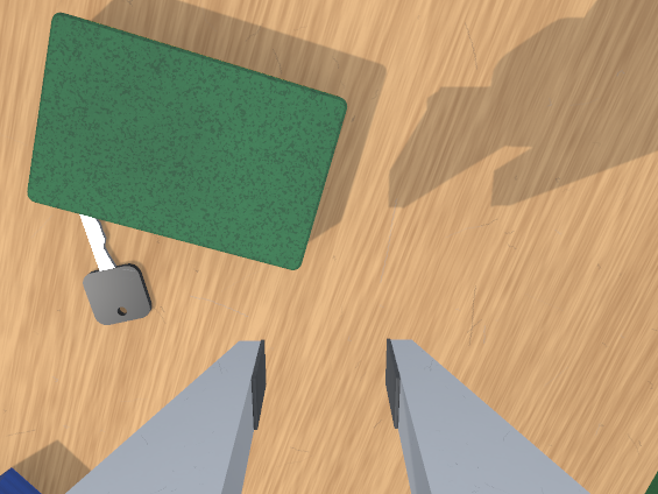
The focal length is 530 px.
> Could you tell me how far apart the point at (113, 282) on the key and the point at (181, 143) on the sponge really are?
7.4 centimetres.
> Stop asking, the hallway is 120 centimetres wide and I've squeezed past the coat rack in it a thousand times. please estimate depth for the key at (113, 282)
22.2 centimetres.
